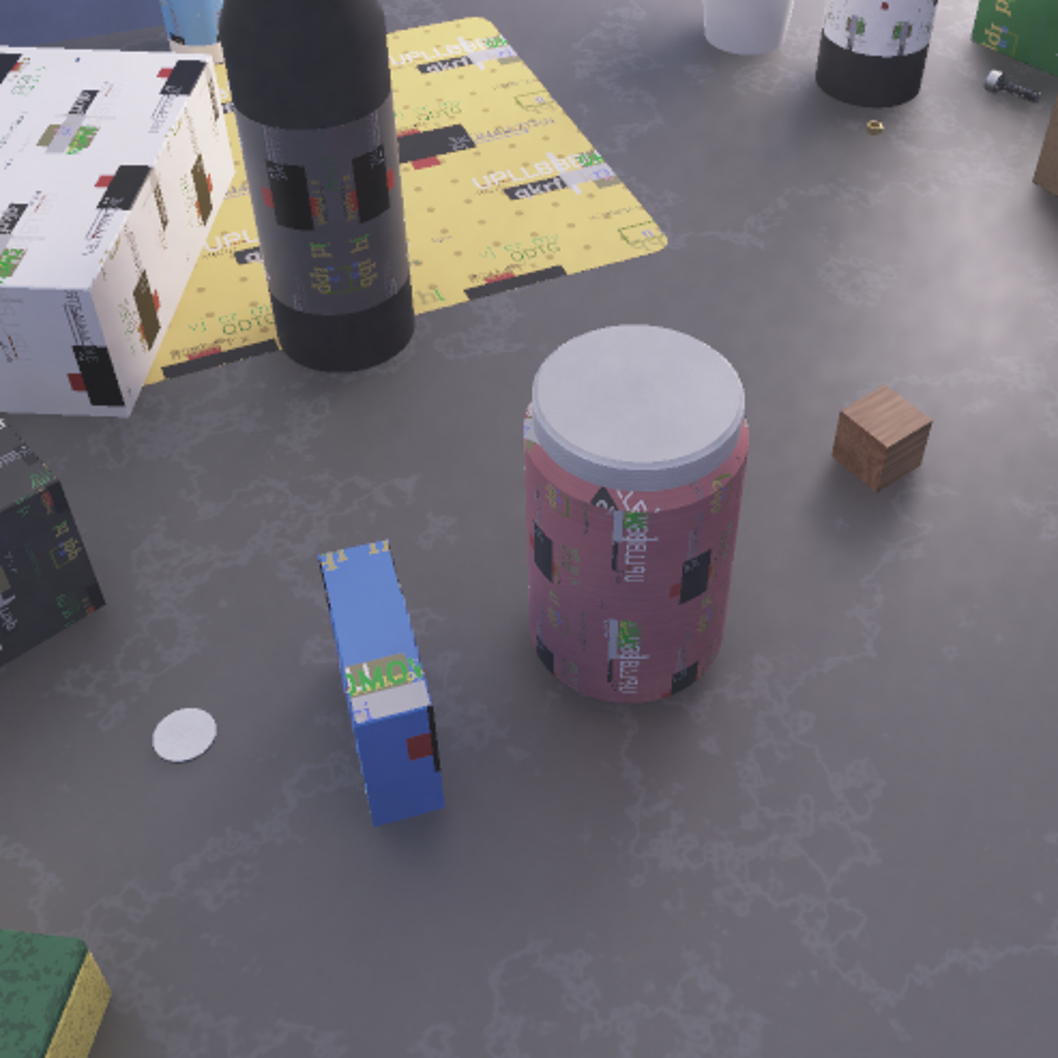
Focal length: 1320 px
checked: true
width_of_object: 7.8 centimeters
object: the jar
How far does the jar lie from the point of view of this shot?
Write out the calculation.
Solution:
Real size = 7.8 cm (from the question)
Edges: (526, 513), (739, 513)
Apparent size = 739 − 526 = 213 px
Depth = focal length × real size ÷ apparent size = 1320 × 7.8 ÷ 213 = 48.3 cm
